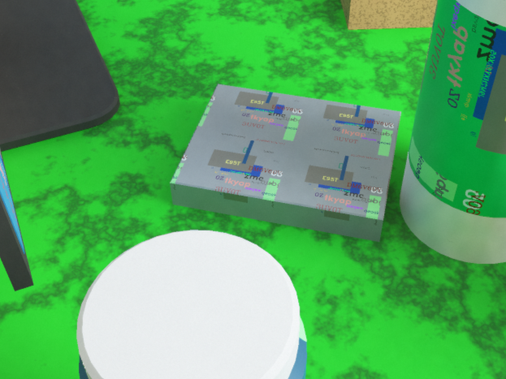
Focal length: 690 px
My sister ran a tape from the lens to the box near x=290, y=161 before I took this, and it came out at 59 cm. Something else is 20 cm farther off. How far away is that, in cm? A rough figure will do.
It works out to 79 cm.
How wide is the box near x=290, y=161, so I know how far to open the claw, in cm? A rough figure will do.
17 cm
